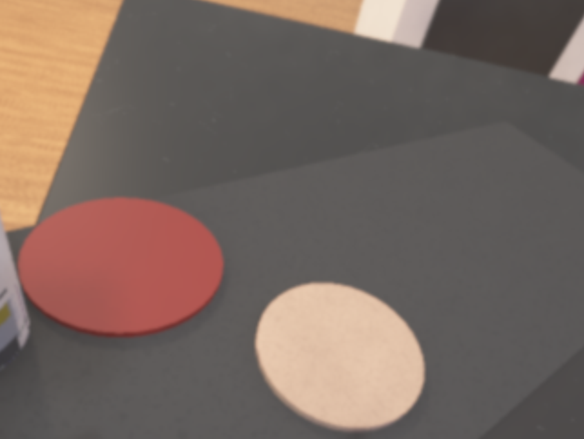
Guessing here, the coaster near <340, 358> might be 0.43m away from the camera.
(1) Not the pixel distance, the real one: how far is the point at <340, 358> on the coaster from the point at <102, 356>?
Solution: 0.112m
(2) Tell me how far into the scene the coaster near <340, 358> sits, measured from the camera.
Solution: 0.232m
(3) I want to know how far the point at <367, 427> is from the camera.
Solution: 0.205m
